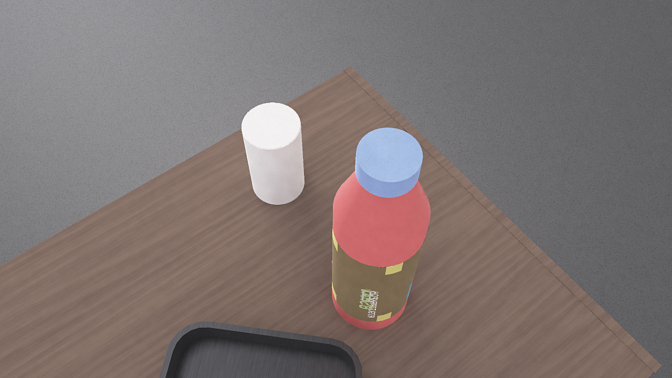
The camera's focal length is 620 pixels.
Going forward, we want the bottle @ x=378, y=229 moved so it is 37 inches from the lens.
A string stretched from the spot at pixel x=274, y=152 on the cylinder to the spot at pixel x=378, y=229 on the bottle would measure 5 inches.
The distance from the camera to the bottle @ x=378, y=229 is 12 inches.
